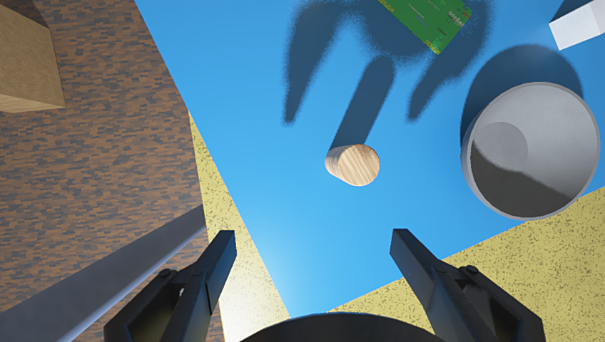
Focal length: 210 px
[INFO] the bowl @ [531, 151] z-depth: 0.218 metres
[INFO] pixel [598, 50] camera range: 0.217 metres
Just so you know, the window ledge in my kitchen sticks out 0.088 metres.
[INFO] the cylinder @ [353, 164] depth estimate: 0.15 metres
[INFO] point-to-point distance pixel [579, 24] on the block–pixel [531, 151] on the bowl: 0.12 metres
